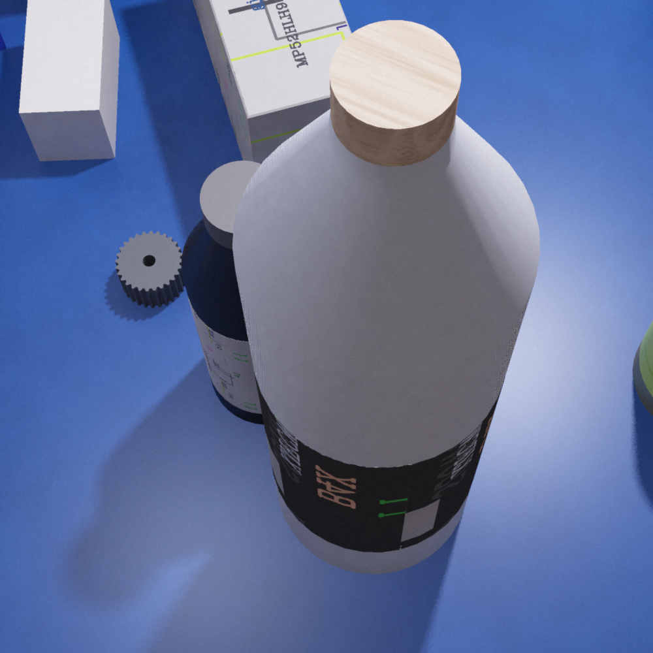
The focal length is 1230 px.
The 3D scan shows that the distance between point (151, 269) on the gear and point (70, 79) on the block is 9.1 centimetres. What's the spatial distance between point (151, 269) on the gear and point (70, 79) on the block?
It's 9.1 centimetres.

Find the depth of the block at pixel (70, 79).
The depth is 52.7 centimetres.

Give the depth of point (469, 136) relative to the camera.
27.4 centimetres.

